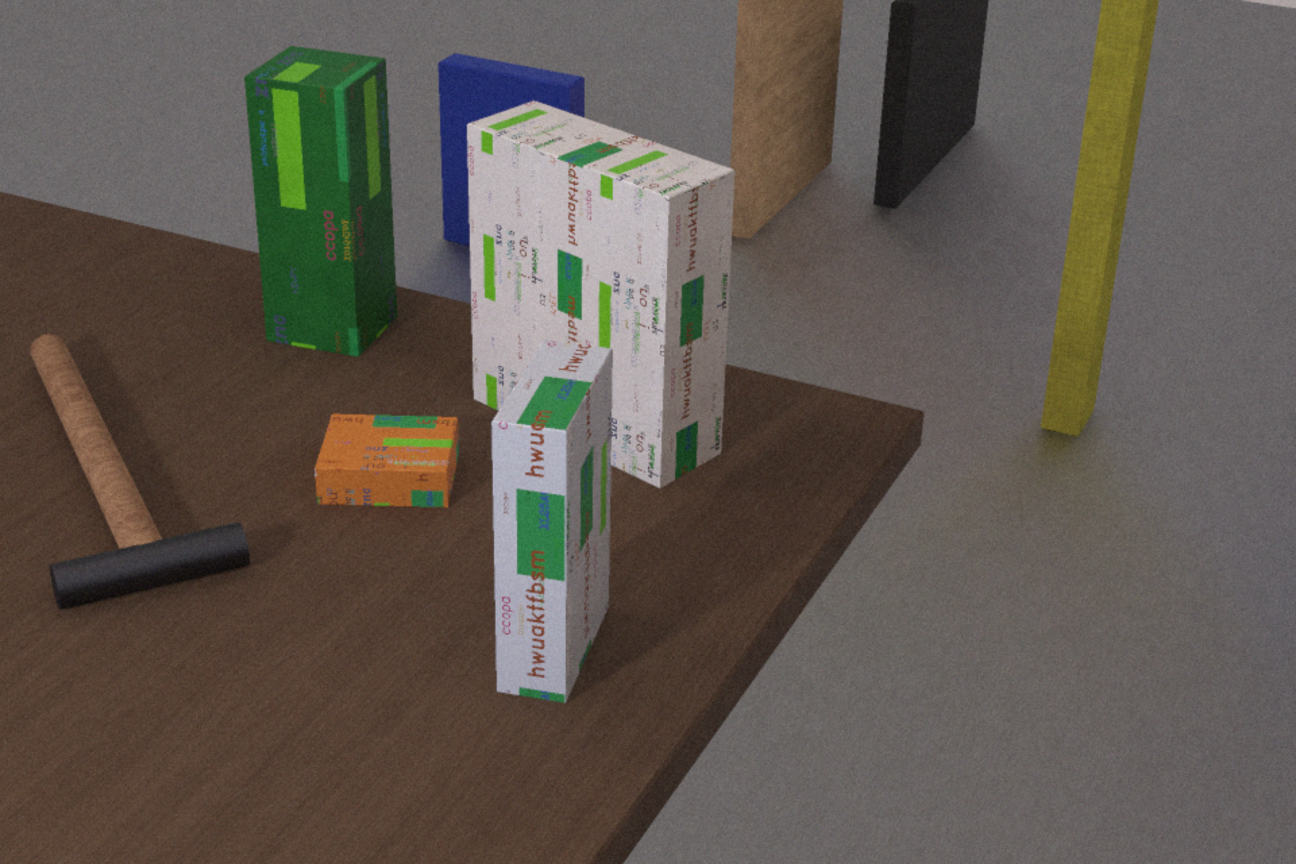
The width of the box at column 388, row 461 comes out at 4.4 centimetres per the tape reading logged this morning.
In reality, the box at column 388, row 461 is 4.4 centimetres wide.
